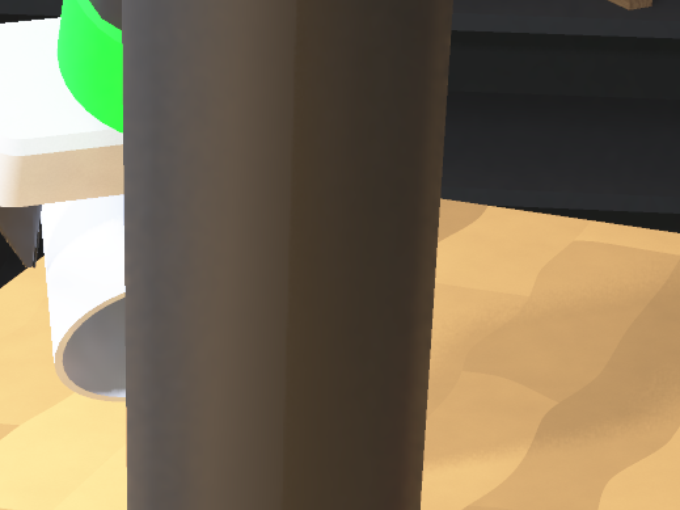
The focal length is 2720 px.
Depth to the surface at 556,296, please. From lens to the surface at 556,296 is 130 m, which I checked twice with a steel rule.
130 m can't be right. It looks like about 129.4 cm.
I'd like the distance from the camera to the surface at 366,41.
55.2 cm
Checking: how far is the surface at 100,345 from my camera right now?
100.7 cm
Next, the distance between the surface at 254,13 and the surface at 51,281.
44.5 cm
